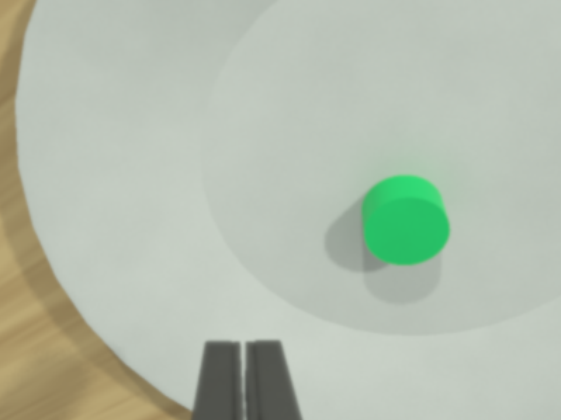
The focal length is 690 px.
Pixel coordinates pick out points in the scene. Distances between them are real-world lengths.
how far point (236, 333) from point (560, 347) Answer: 99 mm.
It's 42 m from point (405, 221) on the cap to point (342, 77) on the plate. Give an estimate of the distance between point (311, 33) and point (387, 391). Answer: 122 mm.
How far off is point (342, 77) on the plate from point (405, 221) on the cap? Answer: I think there's been a mix-up: it looks like 42 mm, not 42 m.
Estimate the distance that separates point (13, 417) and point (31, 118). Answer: 148 mm.
